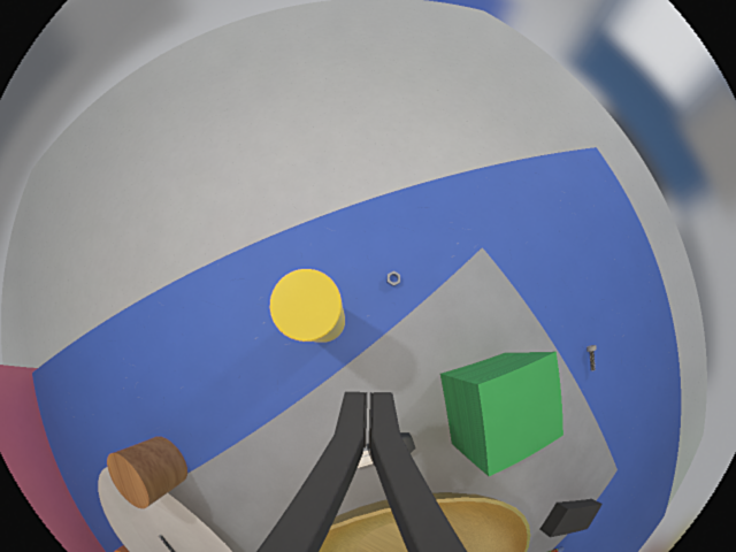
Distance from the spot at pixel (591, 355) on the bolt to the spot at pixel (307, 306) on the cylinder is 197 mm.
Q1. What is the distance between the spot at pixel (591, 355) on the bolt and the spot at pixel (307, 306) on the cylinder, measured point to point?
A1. 197 mm

